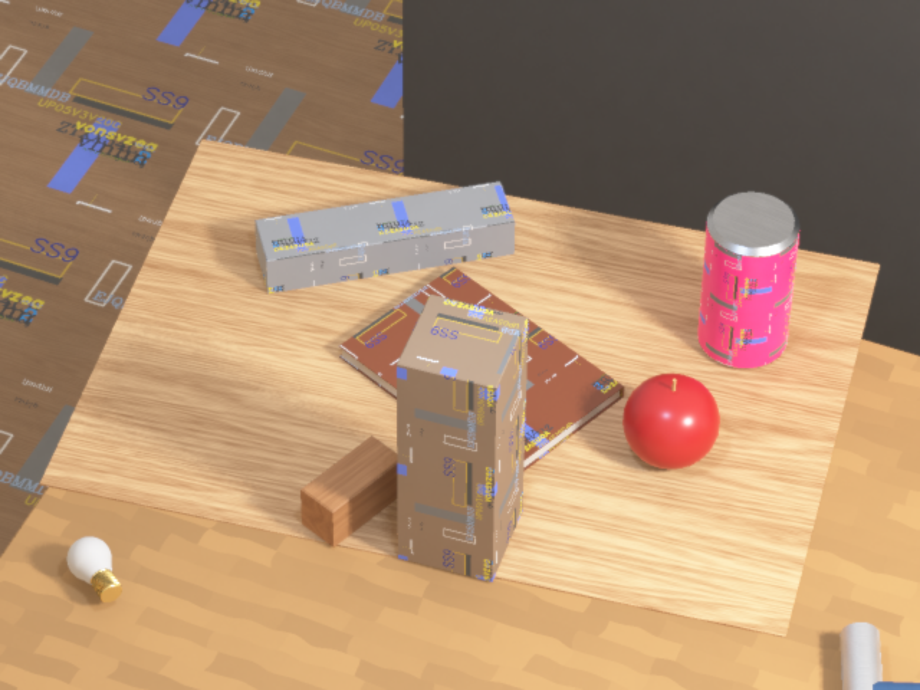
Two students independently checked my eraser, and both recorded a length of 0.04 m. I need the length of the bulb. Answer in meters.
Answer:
0.05
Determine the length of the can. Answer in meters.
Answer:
0.13
